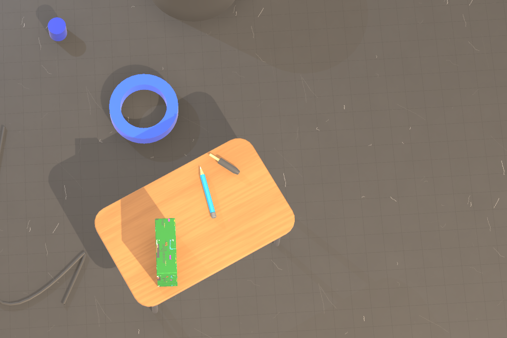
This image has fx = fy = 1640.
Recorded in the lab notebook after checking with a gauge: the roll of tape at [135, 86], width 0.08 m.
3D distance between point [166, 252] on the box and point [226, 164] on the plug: 0.14 m
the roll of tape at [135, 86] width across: 0.08 m
